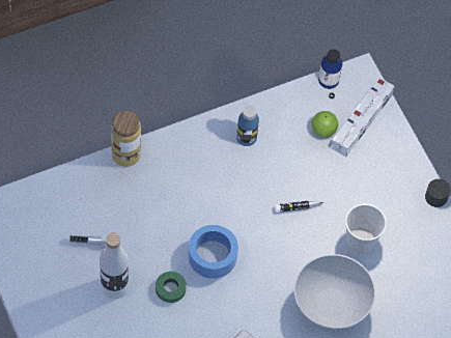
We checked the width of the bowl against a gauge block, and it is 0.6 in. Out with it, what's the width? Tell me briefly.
I think there's been a mix-up: it looks like 0.6 feet, not 0.6 in.

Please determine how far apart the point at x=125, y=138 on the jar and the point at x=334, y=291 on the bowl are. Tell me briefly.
Looks like 1.8 feet.

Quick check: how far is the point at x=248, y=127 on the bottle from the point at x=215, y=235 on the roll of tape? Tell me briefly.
About 0.8 feet apart.

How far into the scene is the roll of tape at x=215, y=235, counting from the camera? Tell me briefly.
The depth is 12.2 feet.

